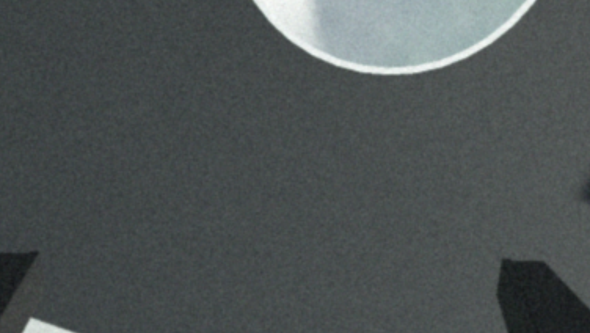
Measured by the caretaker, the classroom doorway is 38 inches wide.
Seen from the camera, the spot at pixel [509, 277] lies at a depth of 4.8 inches.
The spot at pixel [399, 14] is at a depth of 13.3 inches.
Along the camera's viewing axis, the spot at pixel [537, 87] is 14.7 inches out.
